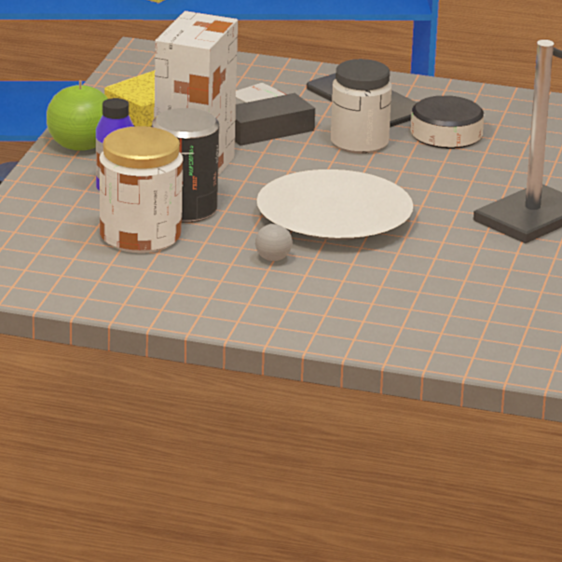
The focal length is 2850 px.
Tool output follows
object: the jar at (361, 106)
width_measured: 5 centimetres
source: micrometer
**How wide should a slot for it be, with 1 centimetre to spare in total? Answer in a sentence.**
That would be 6 centimetres.

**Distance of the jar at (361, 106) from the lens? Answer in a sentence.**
Measured from the camera, the jar at (361, 106) is 246 centimetres away.

